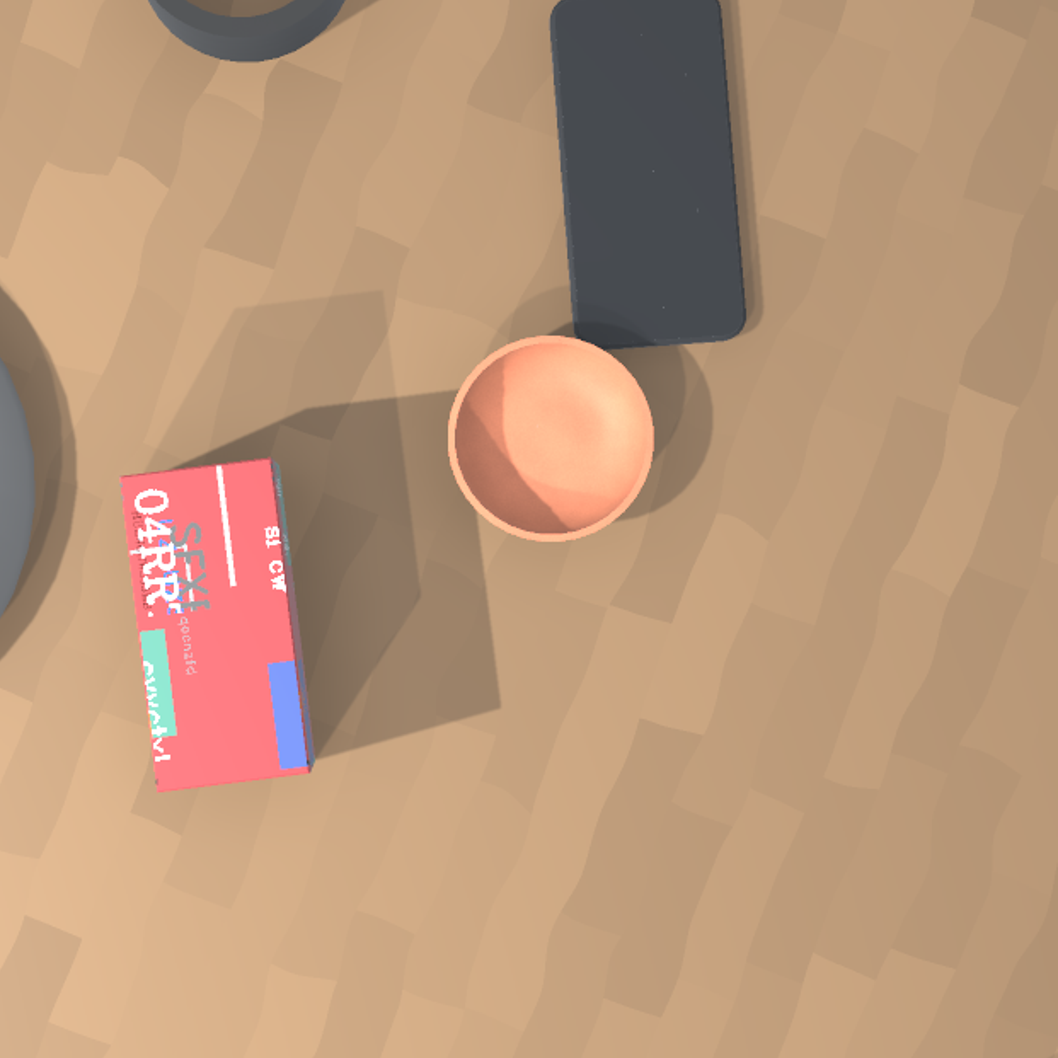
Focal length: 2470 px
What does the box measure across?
Approximately 6.2 centimetres
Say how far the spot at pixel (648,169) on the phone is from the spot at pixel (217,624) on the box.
Approximately 26.7 centimetres
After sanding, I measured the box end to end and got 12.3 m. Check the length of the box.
I think there's been a mix-up: it looks like 12.3 centimetres, not 12.3 m.
